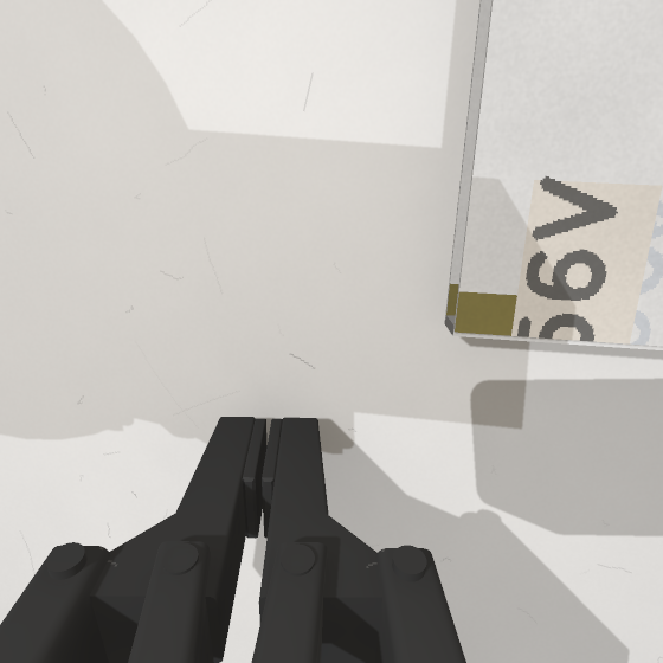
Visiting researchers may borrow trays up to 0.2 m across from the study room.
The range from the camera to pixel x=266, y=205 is 0.093 m.
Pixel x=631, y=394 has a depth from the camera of 0.095 m.
